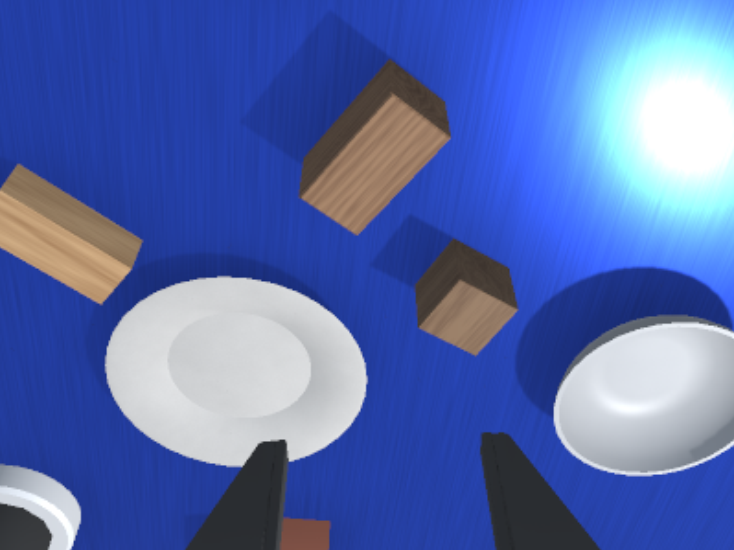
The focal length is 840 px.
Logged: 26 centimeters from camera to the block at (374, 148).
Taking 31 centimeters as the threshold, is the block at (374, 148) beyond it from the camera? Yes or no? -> no
